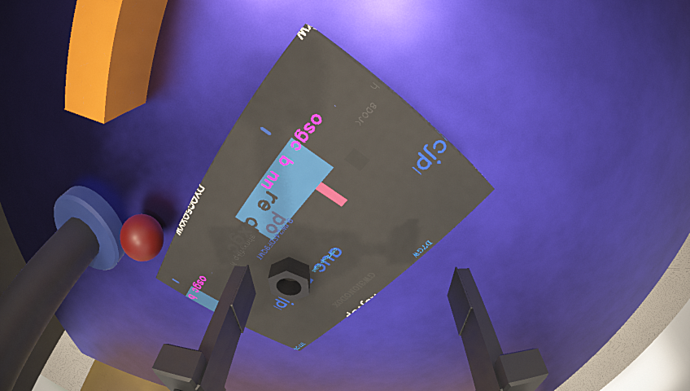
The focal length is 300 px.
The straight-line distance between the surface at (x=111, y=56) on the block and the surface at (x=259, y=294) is 18.7cm.
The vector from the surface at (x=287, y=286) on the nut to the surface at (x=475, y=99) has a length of 18.1cm.
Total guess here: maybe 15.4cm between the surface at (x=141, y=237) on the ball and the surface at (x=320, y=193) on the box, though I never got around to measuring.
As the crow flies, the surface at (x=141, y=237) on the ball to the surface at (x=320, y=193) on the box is 15.1cm.
